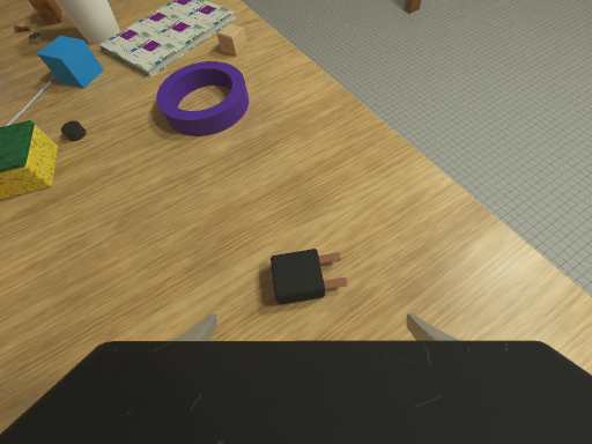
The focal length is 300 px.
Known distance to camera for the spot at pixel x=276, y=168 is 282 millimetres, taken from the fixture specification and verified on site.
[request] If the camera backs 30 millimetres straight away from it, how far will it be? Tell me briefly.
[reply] Going by the figure you gave, it's 312 millimetres.
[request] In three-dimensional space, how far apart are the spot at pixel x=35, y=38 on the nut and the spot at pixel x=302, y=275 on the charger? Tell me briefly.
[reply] It comes to 512 millimetres.
